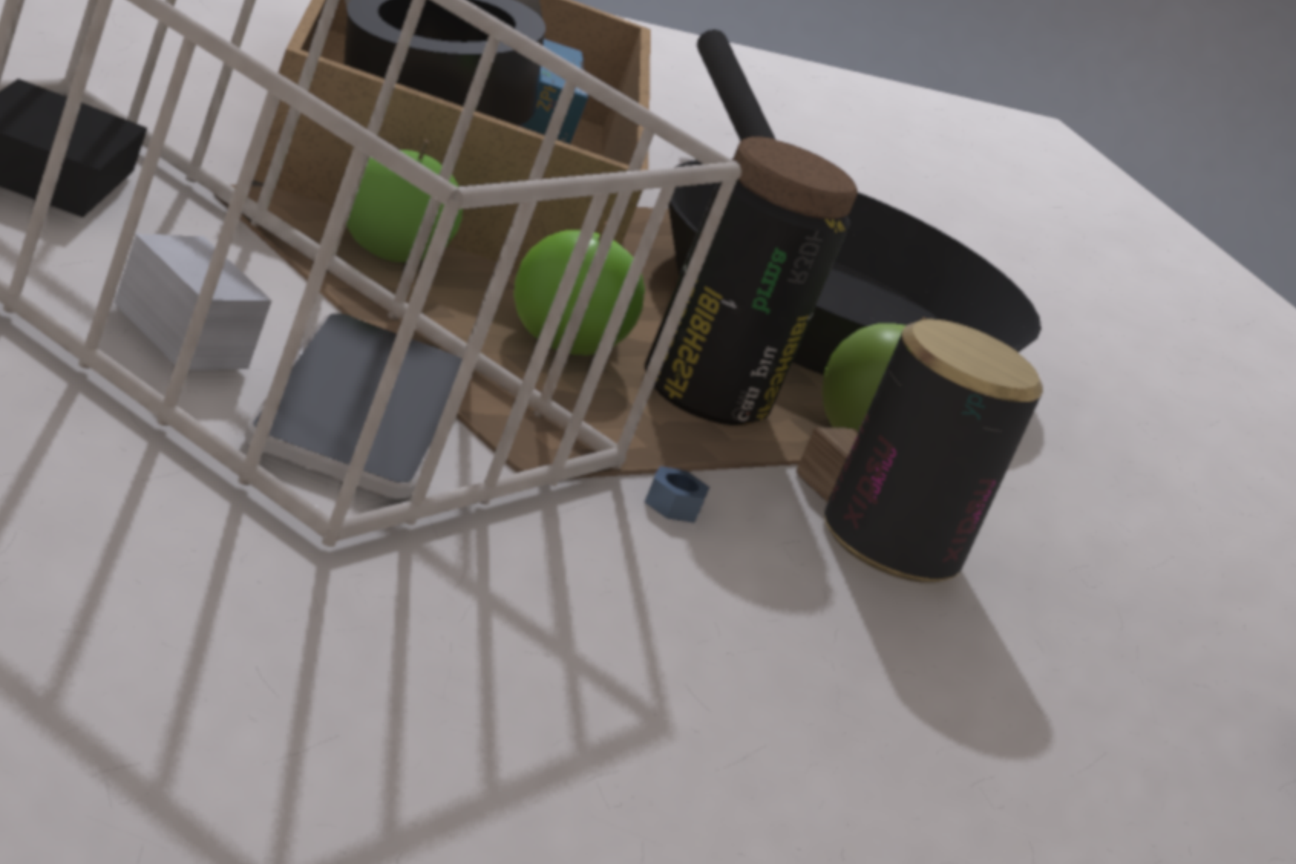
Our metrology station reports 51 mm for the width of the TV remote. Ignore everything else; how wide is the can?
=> About 73 mm across.
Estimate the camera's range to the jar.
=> Somewhere near 1229 mm.
